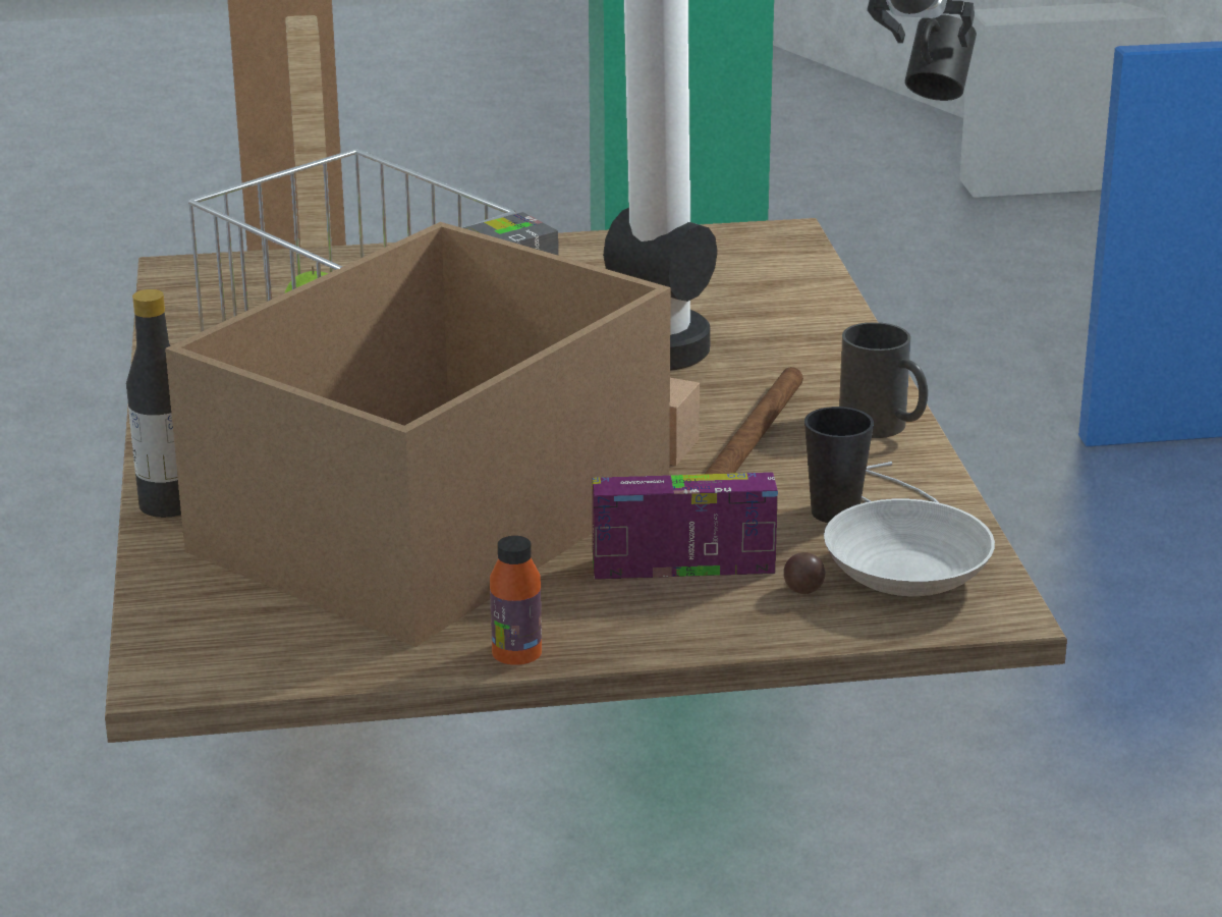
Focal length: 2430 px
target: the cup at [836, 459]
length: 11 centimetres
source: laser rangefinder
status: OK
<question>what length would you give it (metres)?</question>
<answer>0.11 meters.</answer>
